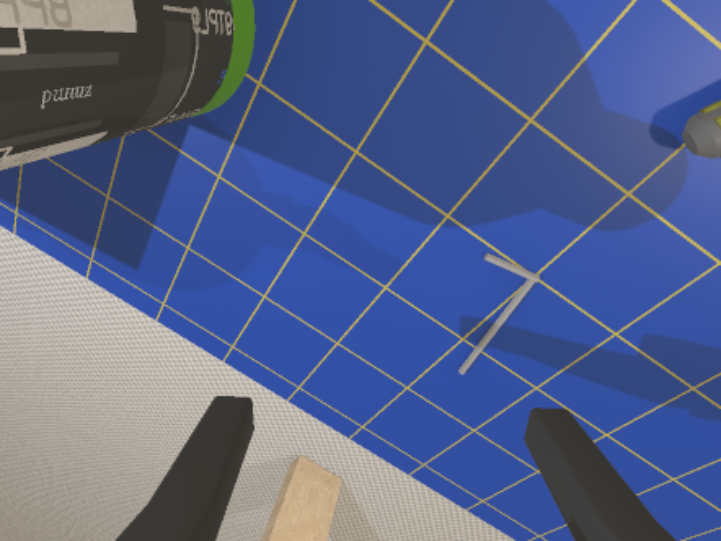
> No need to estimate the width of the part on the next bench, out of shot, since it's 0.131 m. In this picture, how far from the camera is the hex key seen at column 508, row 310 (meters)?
0.158
